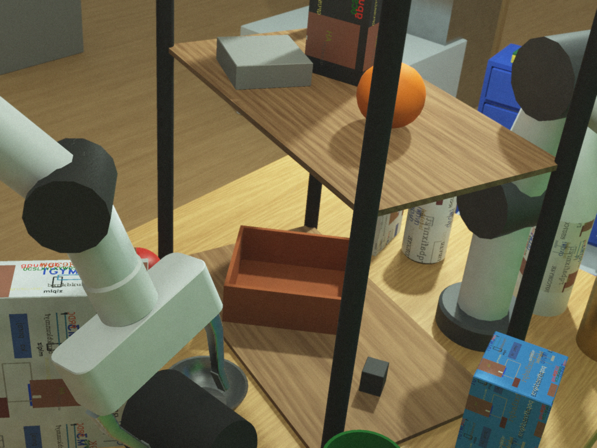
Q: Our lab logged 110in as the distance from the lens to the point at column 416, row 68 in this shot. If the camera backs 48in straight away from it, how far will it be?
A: That would be 158in.
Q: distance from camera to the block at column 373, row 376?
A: The camera is 38in from the block at column 373, row 376.
